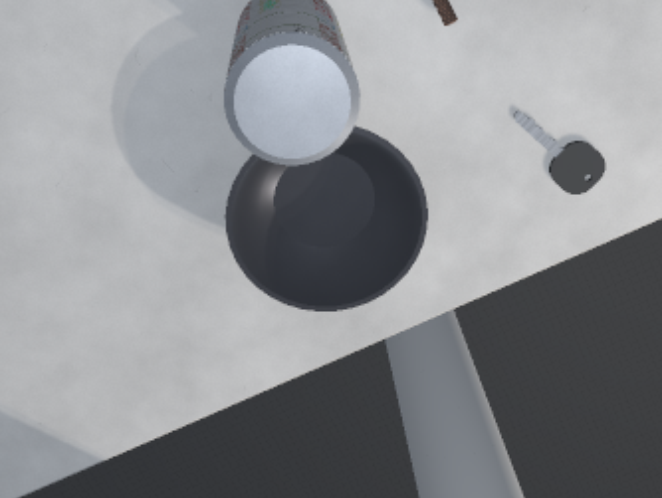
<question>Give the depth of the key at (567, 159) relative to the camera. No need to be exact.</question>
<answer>About 52cm.</answer>
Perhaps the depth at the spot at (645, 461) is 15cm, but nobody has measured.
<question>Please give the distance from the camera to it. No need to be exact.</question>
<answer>About 168cm.</answer>
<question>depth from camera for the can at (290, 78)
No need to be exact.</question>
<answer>About 36cm.</answer>
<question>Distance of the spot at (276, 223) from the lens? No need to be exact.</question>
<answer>About 52cm.</answer>
